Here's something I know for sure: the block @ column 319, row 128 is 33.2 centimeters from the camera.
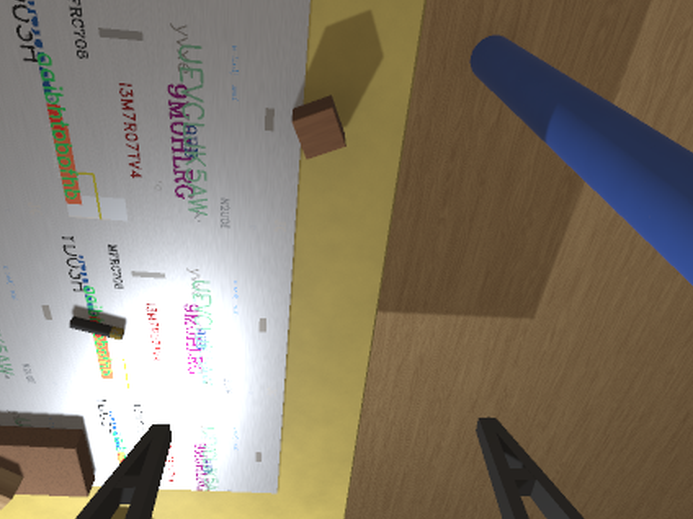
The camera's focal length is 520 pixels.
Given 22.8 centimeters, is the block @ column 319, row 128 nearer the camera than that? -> nope
